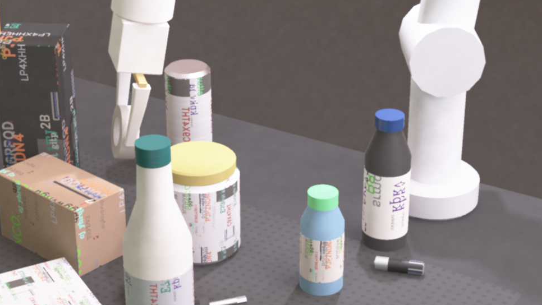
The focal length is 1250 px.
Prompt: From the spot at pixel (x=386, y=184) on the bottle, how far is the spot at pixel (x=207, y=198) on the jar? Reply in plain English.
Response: Roughly 186 millimeters.

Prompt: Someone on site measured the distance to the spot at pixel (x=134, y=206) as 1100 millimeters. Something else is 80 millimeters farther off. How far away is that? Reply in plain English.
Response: It works out to 1180 millimeters.

